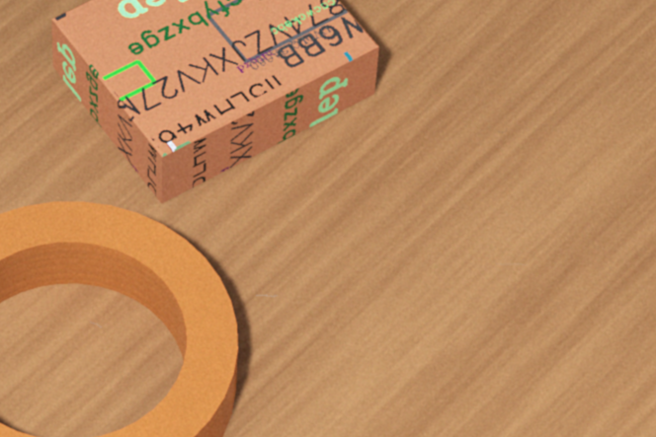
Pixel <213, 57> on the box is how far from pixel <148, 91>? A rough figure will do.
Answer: Around 0.03 m.
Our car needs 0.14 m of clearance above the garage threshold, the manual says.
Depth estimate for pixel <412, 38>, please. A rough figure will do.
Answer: Around 1.19 m.
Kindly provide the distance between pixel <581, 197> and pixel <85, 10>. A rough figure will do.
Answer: Around 0.18 m.
